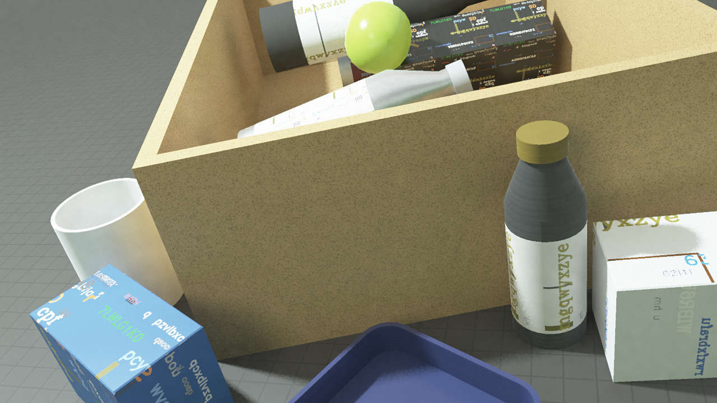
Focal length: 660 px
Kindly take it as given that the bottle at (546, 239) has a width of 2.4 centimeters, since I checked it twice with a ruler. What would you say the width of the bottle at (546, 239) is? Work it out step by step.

Actual size = 2.4 cm (from the question)
No estimate is needed, so the answer is 2.4 cm.
